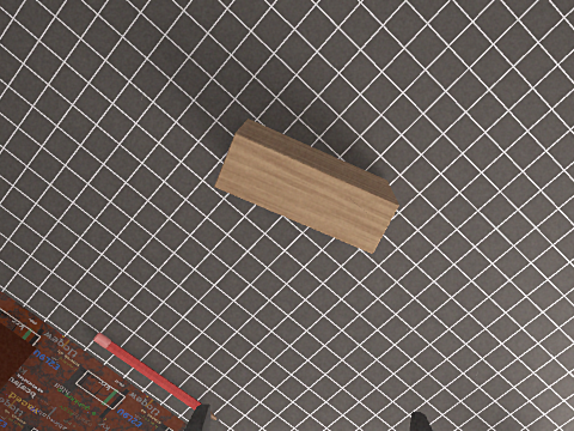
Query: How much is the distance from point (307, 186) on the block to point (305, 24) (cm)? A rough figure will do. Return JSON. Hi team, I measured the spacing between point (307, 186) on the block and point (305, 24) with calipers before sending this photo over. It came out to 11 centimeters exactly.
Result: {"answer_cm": 11}
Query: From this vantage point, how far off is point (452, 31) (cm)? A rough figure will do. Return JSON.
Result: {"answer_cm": 31}
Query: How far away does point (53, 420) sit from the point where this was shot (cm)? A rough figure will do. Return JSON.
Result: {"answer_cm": 144}
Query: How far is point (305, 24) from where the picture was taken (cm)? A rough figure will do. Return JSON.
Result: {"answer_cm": 32}
